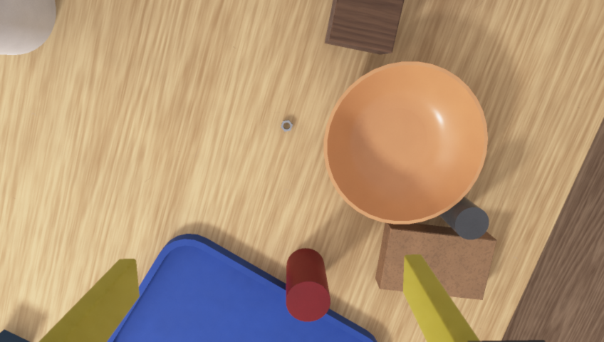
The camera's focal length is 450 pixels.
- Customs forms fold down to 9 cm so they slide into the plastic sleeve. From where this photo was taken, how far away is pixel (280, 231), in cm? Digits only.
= 44.3
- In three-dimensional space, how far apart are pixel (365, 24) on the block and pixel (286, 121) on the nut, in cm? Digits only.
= 11.2
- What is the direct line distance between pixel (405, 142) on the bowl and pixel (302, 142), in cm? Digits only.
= 9.6
